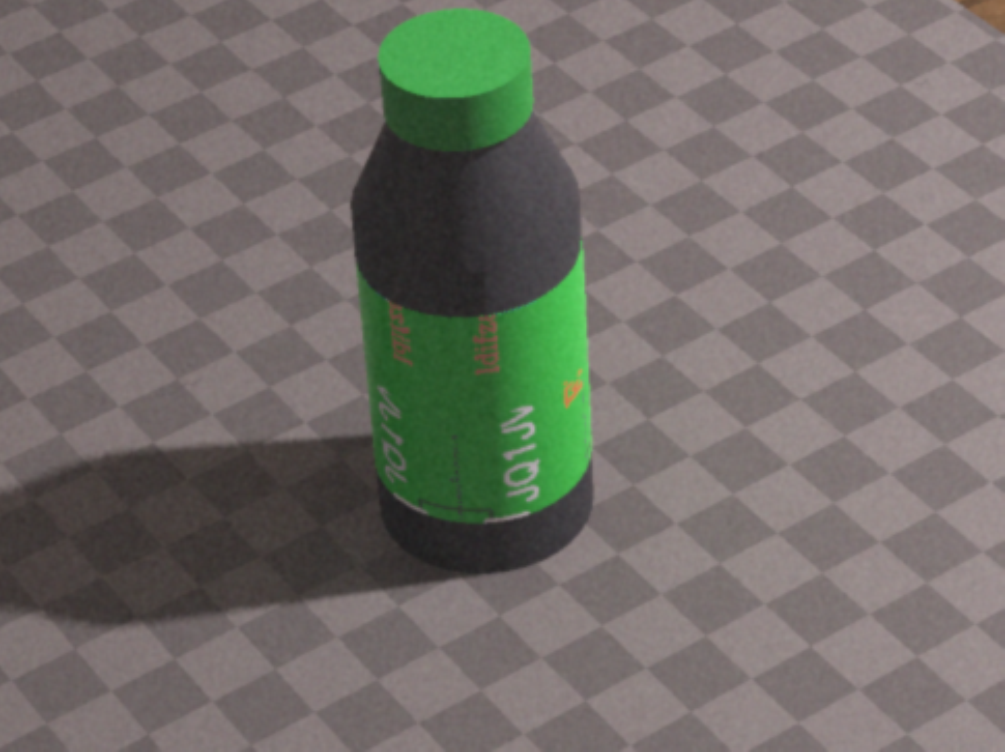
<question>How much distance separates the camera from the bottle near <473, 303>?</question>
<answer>71 centimeters</answer>
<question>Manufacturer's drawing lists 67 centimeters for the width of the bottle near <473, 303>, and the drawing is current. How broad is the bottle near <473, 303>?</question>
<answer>It looks closer to 4.6 centimeters, so I'd double-check that 67 centimeters.</answer>
